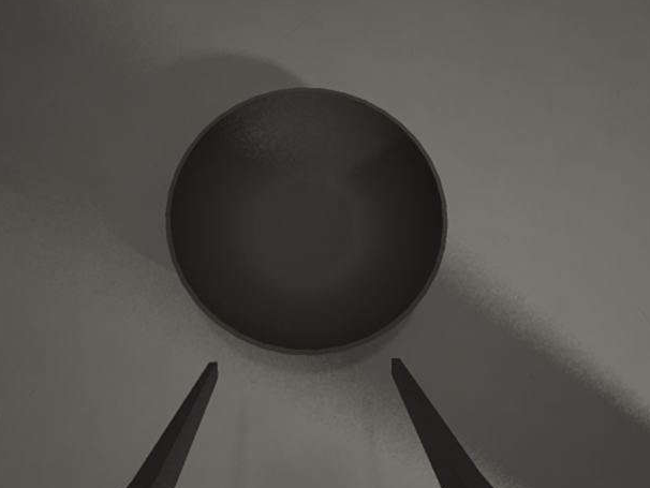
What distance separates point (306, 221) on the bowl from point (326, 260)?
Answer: 34 millimeters.
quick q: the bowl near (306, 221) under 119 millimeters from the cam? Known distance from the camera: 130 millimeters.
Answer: No.
